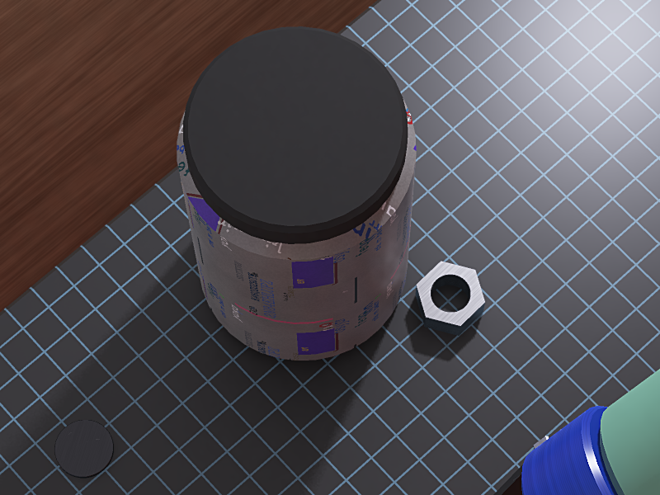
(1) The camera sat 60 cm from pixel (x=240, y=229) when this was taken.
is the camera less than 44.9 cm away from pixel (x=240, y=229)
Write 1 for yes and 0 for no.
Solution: 0
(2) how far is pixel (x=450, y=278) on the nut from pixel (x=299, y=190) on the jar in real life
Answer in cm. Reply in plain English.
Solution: I get 12.1 cm.
